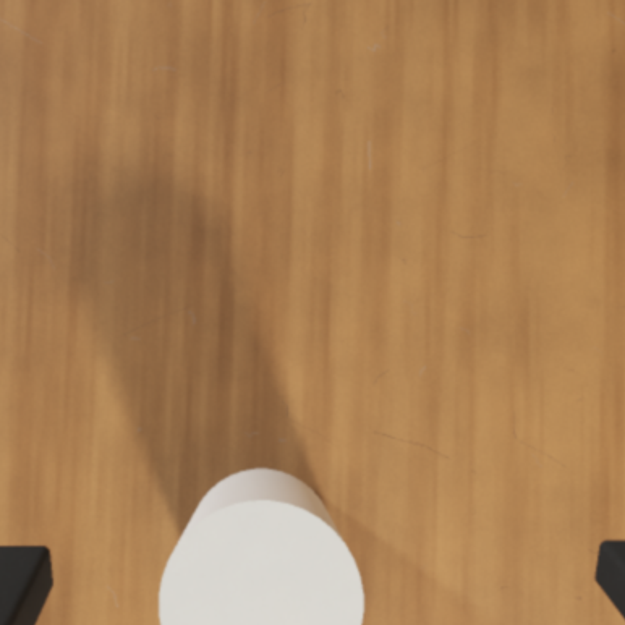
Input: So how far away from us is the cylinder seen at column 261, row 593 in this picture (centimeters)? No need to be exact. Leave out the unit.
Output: 17
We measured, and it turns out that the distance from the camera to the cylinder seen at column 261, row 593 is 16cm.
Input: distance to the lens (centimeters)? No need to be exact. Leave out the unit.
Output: 16
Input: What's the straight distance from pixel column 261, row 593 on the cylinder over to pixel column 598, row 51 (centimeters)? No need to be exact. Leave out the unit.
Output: 21
